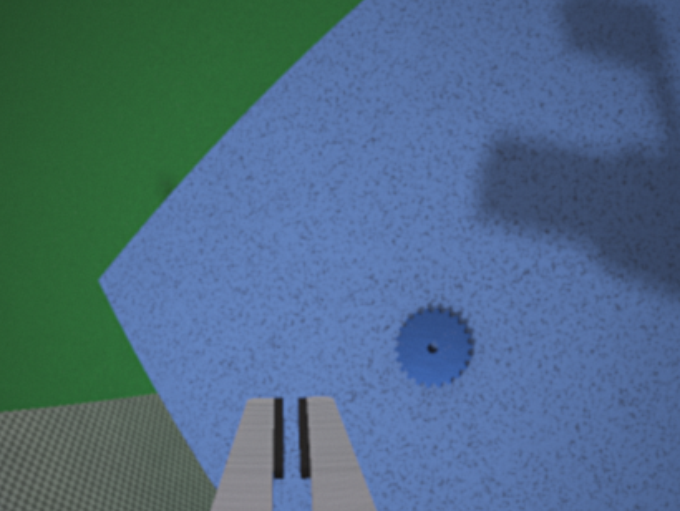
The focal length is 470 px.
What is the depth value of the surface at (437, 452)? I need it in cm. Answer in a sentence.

Measured from the camera, the surface at (437, 452) is 30 cm away.

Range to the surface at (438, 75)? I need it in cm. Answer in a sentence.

The distance from the camera to the surface at (438, 75) is 34 cm.

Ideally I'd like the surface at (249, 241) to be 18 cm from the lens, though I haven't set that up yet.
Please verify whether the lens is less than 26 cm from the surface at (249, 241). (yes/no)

no

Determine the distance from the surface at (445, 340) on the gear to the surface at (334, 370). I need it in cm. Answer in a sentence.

Measured in 3D, the distance from the surface at (445, 340) on the gear to the surface at (334, 370) is 9 cm.

